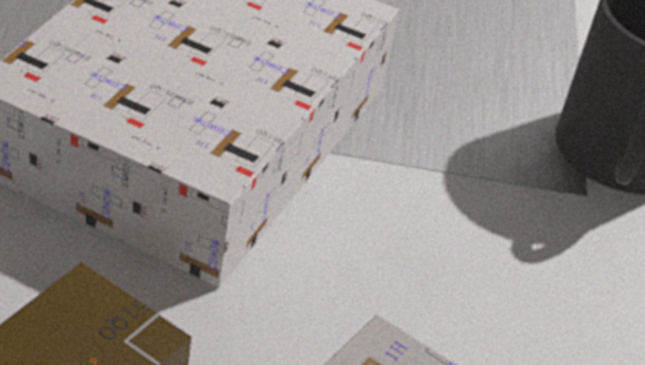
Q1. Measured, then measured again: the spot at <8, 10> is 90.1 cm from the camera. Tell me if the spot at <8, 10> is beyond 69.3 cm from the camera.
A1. yep

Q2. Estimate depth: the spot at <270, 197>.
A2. It's 75.9 cm away.

